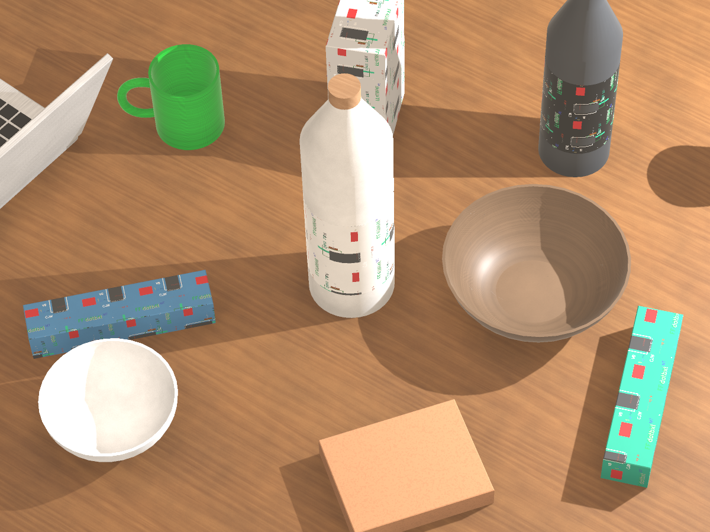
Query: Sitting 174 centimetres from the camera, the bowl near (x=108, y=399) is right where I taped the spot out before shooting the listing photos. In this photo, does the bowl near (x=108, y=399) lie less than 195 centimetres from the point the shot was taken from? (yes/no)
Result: Yes
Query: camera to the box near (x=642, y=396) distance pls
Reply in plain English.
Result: It's 170 centimetres away.
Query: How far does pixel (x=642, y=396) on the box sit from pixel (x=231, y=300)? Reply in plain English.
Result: It comes to 34 centimetres.
